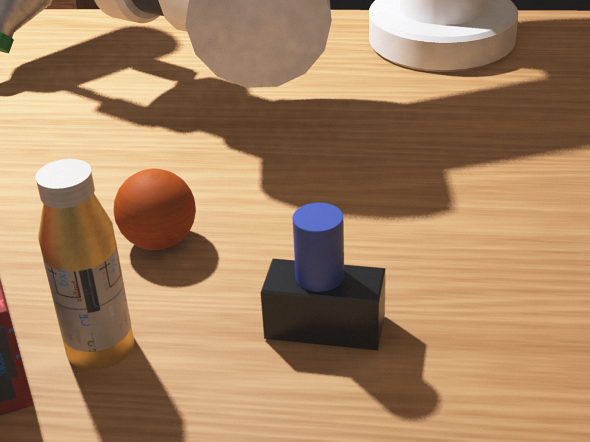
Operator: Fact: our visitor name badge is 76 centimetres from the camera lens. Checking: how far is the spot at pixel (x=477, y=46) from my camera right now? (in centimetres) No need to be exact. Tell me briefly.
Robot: About 87 centimetres from the camera.
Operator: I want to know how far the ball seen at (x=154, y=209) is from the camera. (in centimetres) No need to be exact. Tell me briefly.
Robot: The depth is 64 centimetres.
